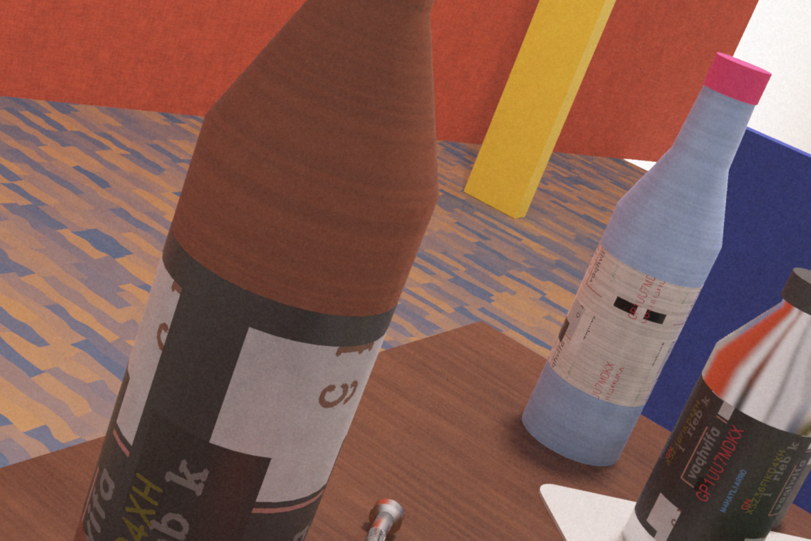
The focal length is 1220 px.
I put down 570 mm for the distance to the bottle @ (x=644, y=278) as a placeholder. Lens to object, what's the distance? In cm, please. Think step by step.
Real span ≈ 23.3 cm
Opposite edges: (559, 454), (747, 61)
Span in pixels = √((747 − 559)² + (454 − 61)²) = 436 px
Distance = focal length × real span ÷ span in pixels = 1220 × 23.3 ÷ 436 = 65.2 cm
